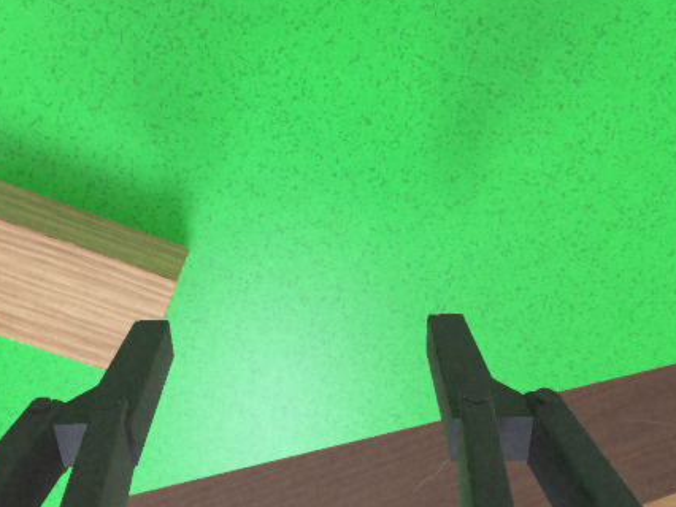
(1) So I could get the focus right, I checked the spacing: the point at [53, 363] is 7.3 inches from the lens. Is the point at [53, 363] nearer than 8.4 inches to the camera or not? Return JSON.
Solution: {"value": true}
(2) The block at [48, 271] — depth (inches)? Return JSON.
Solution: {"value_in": 6.1}
